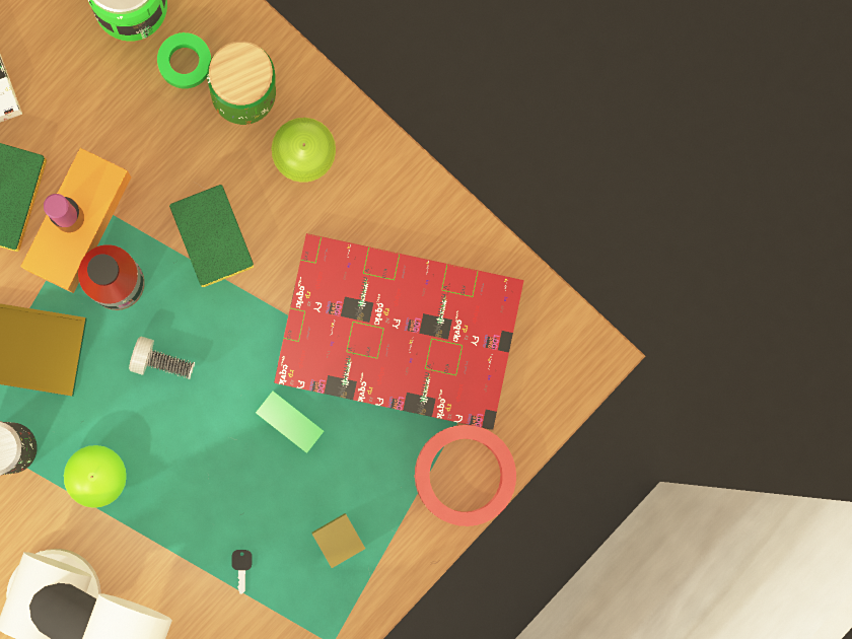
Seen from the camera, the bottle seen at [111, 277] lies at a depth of 2 metres.
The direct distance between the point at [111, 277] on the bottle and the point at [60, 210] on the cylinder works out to 0.08 metres.
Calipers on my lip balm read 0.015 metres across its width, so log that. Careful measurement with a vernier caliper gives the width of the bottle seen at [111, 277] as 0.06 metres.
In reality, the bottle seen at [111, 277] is 0.06 metres wide.
